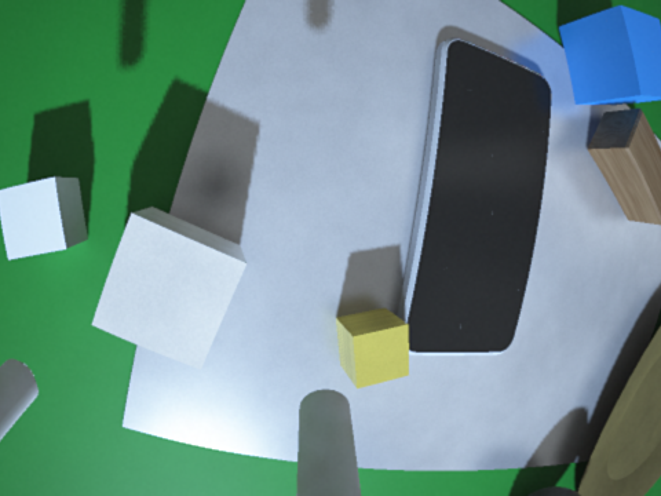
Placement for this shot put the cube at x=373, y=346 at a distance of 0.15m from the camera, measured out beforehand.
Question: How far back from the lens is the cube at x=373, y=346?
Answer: 0.15m.

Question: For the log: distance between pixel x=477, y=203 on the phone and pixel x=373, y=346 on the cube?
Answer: Roughly 0.08m.

